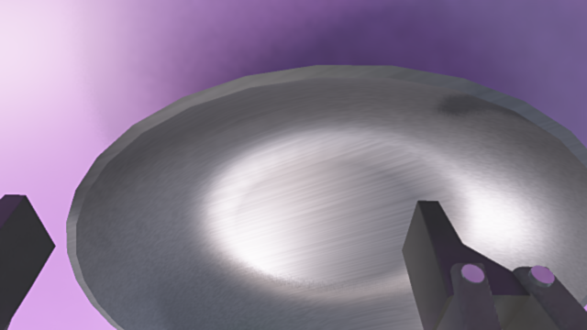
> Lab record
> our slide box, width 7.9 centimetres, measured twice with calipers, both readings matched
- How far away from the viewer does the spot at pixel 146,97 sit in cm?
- 13.4 cm
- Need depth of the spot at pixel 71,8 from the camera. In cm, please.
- 11.5 cm
